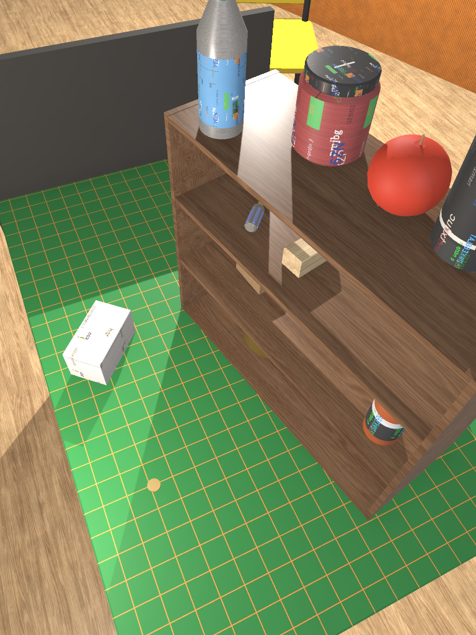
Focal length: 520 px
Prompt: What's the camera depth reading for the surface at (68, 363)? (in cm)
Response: 86.1

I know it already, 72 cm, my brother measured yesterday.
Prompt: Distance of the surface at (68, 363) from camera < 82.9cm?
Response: yes

